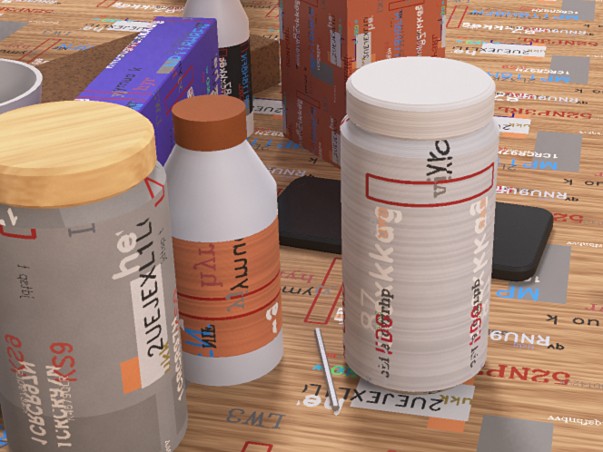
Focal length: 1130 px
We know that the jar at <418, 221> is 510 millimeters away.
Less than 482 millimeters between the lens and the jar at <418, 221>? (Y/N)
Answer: N
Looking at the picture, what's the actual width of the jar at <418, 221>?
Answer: about 72 millimeters
